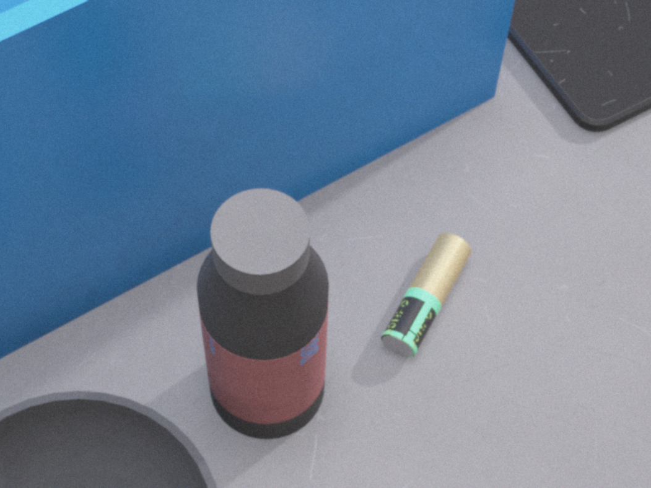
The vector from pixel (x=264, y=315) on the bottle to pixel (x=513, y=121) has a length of 0.192 m.
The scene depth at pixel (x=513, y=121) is 0.584 m.
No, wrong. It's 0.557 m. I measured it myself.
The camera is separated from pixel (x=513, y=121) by 0.557 m.
